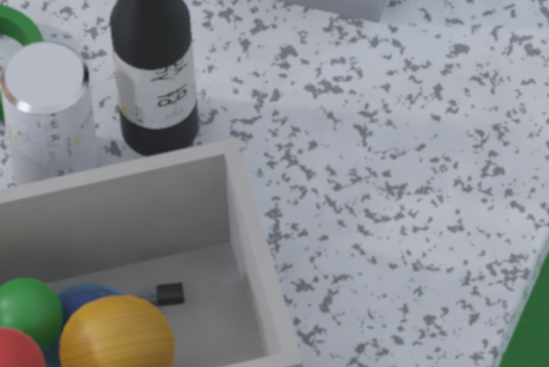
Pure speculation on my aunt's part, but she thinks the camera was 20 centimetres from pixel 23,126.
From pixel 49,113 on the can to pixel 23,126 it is 3 centimetres.
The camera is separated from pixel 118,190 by 315 centimetres.
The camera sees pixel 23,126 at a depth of 319 centimetres.
